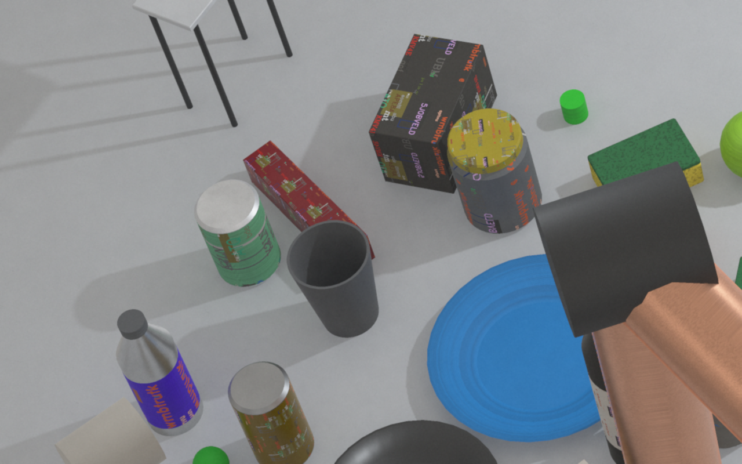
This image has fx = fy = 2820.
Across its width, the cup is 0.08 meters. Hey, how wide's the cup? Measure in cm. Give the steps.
True span = 8.0 cm (from the question)
There's nothing to calculate: the width is 8.0 cm.
